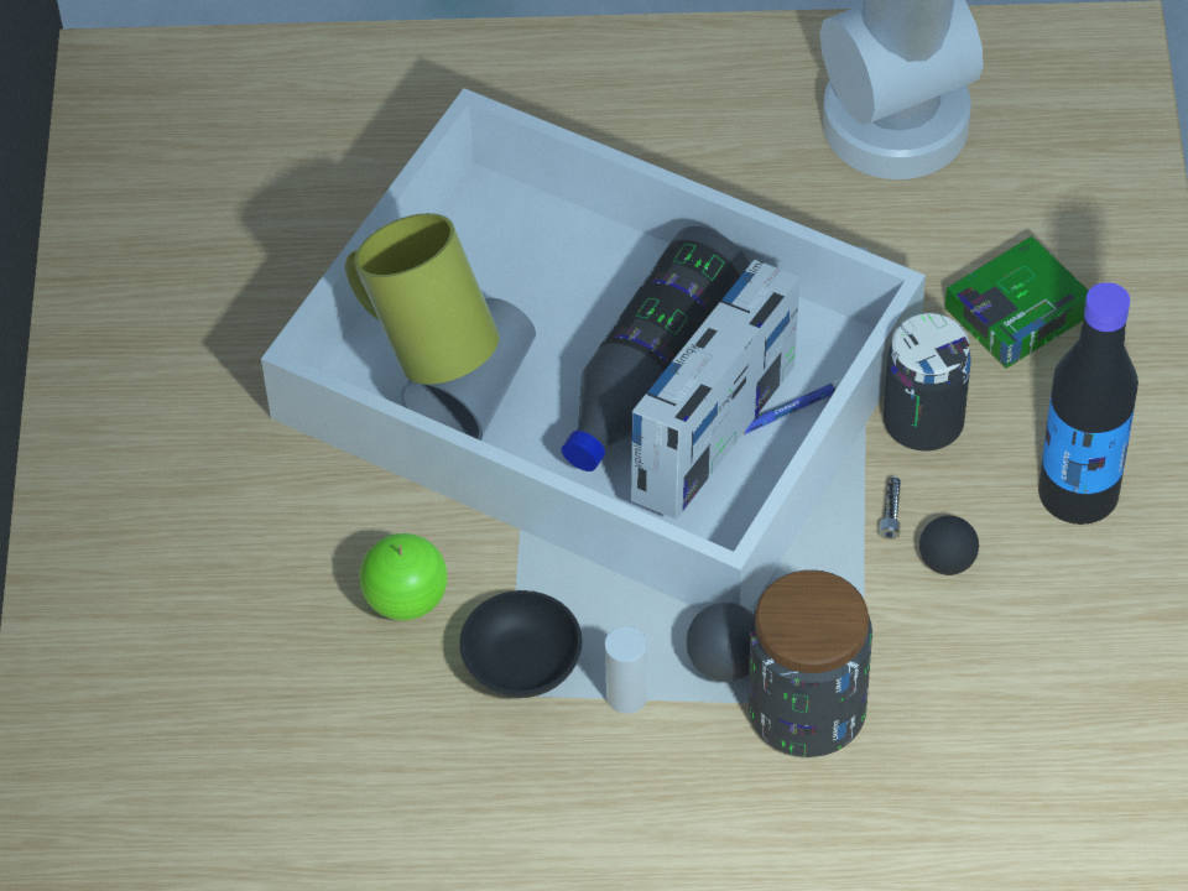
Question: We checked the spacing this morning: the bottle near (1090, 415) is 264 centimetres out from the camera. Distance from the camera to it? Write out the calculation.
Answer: Depth ≈ 264.0 cm (from the question)
So the depth is 264.0 cm.
